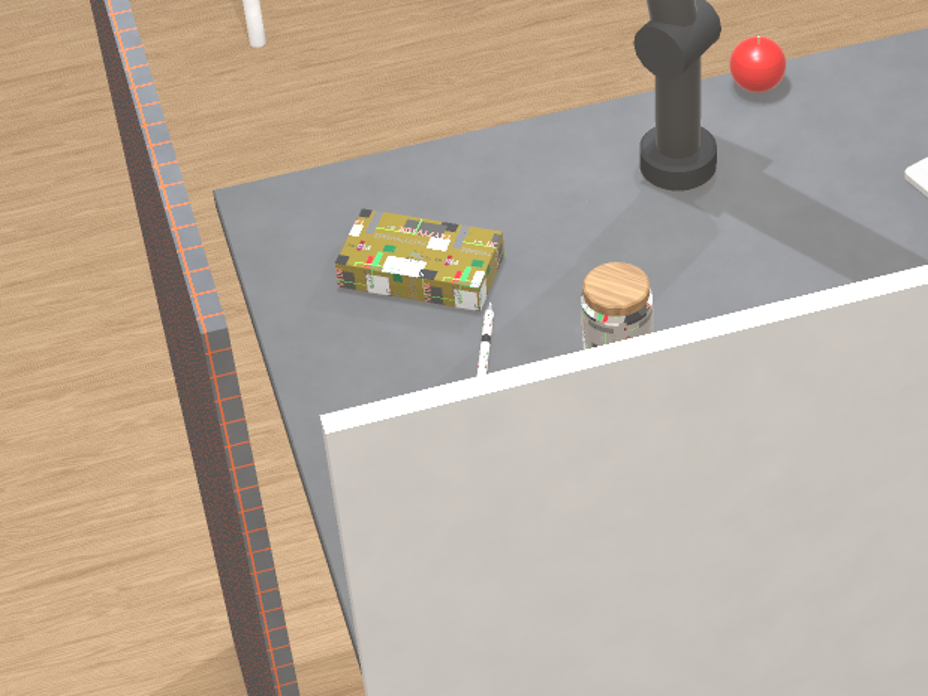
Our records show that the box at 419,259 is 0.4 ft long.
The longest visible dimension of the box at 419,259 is 0.4 ft.
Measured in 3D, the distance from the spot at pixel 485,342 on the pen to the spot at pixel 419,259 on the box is 0.3 ft.
